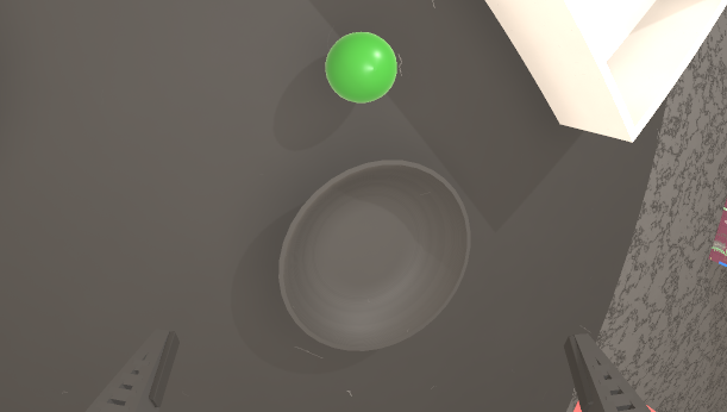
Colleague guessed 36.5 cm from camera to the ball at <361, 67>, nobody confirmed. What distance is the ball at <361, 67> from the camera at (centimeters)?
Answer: 26.1 cm
